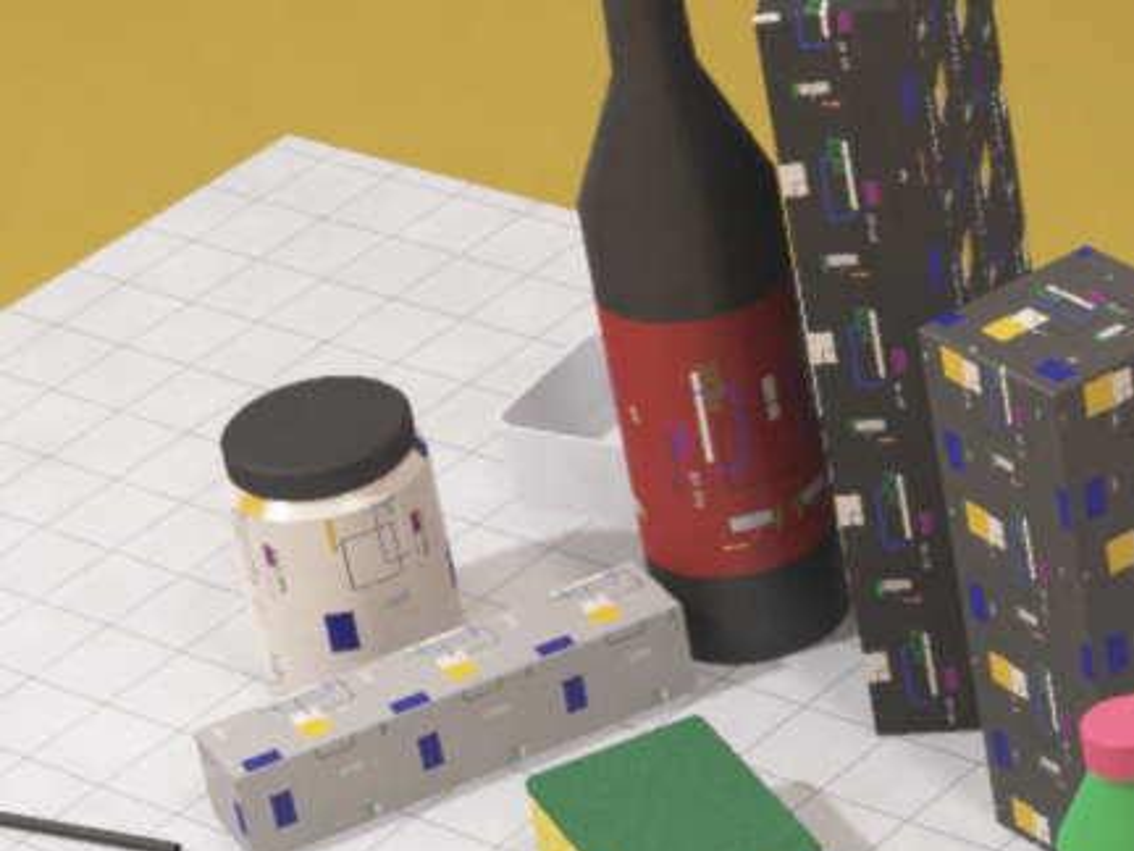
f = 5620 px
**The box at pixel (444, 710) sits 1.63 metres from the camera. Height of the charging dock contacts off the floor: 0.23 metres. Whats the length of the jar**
0.09 metres end to end.

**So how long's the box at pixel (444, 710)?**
0.15 metres.

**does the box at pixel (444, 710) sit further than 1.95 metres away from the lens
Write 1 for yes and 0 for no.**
0

